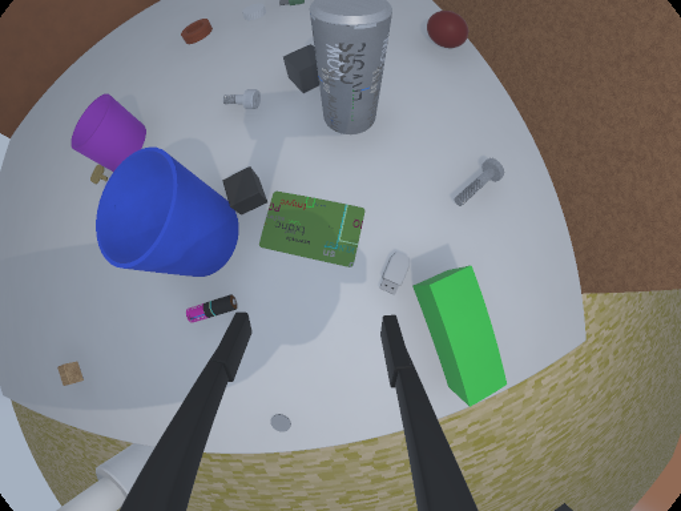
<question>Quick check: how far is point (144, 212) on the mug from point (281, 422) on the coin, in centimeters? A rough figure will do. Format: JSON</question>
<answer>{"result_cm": 23}</answer>
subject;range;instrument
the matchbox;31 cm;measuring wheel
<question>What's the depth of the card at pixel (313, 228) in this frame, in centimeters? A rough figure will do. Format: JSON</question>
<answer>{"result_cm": 22}</answer>
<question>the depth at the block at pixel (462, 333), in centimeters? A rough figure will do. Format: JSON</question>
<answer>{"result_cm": 16}</answer>
